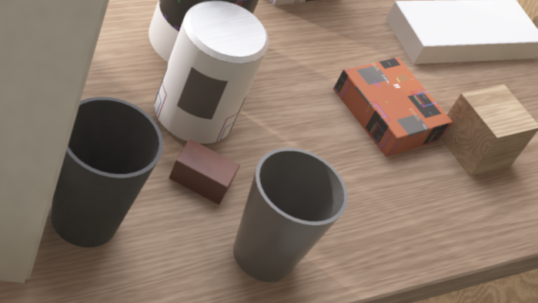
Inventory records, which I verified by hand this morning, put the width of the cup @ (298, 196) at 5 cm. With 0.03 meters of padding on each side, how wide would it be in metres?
0.11 meters
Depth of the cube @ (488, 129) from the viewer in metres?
0.716 meters
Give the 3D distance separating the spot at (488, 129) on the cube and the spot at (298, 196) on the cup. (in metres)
0.173 meters
